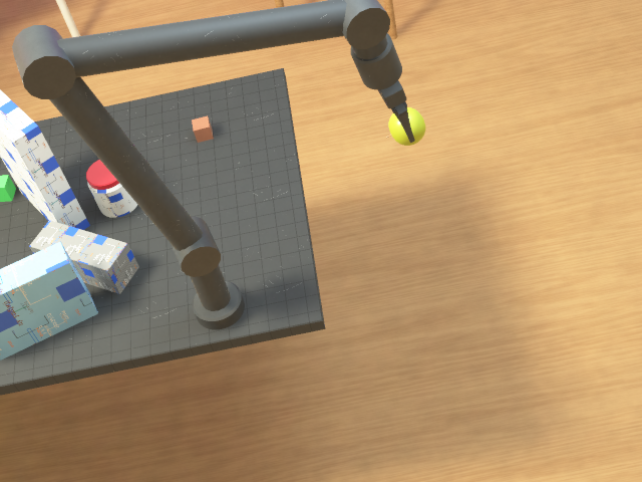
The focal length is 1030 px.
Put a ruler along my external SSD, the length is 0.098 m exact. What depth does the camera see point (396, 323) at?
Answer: 2.64 m
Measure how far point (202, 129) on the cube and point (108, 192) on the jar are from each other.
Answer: 0.26 m
